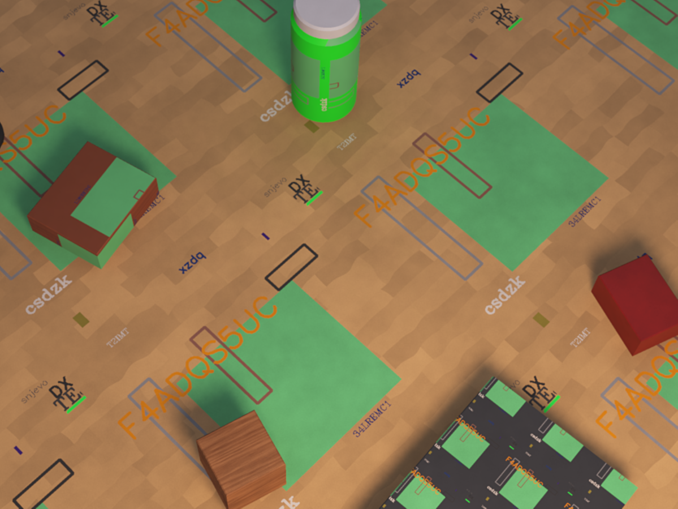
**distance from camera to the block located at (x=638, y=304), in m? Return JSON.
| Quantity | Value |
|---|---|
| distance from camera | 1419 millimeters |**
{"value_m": 1.419}

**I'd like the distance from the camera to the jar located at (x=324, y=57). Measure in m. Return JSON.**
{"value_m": 1.443}

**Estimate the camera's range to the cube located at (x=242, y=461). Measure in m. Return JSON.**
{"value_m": 1.295}

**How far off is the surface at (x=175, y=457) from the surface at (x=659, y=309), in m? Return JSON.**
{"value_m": 0.557}

